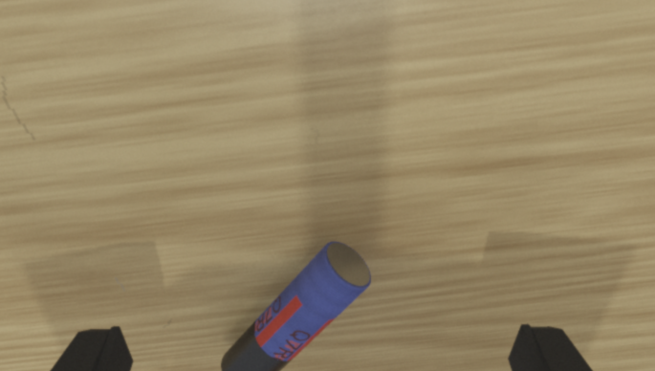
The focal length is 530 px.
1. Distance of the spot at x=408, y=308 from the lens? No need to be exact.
Estimated at 15 centimeters.
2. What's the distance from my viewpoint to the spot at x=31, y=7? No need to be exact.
The camera is 10 centimeters from the spot at x=31, y=7.
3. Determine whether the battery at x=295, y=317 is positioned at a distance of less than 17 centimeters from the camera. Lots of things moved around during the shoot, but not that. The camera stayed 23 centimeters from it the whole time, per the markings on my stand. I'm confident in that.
no
